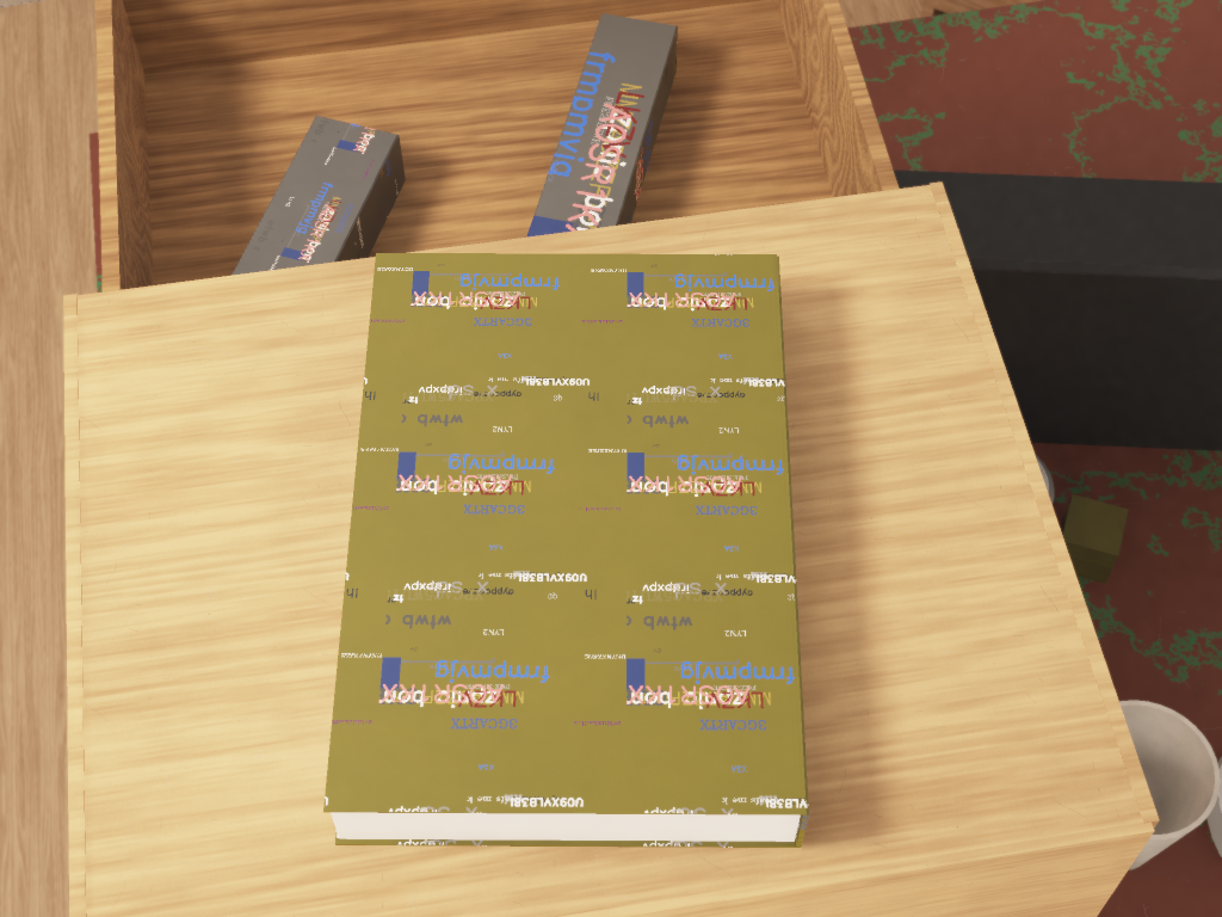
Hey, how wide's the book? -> 16.9 cm
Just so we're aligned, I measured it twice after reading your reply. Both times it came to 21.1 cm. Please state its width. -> 21.1 cm
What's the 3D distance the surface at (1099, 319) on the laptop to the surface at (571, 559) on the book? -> 71.5 cm
